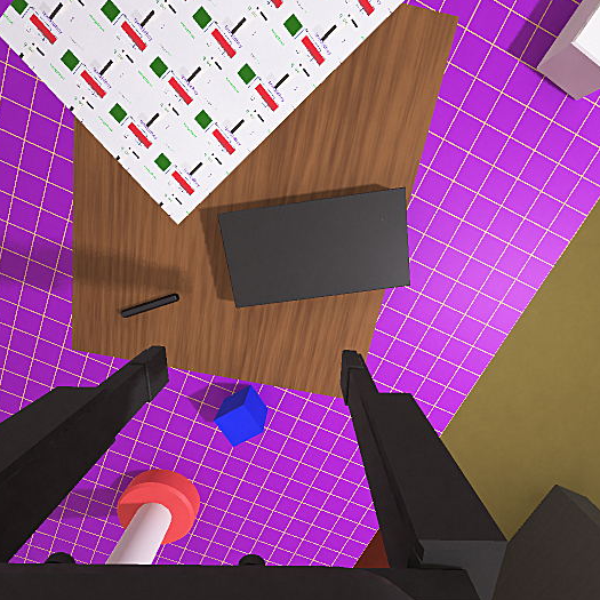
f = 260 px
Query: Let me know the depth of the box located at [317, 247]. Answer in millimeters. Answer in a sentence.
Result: The z-distance from the camera to the box located at [317, 247] is 234 millimeters.
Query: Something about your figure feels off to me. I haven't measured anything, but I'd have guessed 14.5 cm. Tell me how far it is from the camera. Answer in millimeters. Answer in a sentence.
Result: The camera sees the box located at [317, 247] at a depth of 234 millimeters.
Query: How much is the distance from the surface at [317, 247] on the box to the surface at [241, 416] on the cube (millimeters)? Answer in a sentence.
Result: In the real scene, the surface at [317, 247] on the box and the surface at [241, 416] on the cube are separated by 179 millimeters, point to point.
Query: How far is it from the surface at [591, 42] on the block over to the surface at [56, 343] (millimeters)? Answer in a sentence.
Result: The vector from the surface at [591, 42] on the block to the surface at [56, 343] has a length of 537 millimeters.
